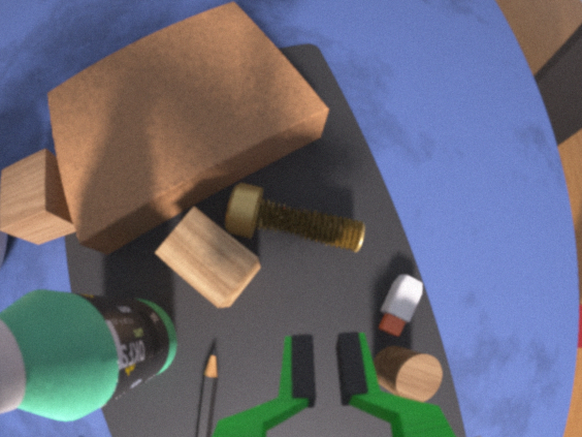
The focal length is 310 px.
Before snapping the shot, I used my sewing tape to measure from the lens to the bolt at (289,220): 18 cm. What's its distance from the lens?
18 cm.
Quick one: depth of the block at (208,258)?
14.9 cm.
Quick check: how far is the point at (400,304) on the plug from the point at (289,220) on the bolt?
8.8 cm.
